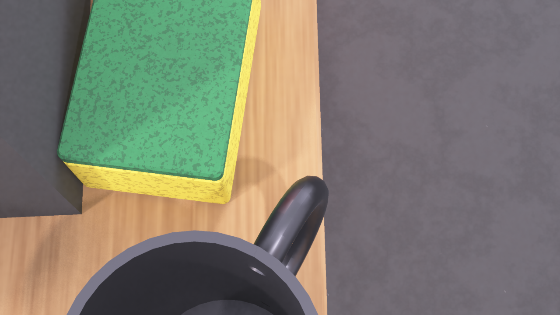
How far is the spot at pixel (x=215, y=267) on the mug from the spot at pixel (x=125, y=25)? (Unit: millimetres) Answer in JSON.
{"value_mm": 115}
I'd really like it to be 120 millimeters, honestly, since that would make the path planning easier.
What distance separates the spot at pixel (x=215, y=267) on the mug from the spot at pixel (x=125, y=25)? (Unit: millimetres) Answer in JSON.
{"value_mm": 115}
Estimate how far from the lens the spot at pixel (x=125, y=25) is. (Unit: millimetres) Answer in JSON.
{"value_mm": 299}
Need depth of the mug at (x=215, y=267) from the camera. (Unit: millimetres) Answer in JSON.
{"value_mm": 234}
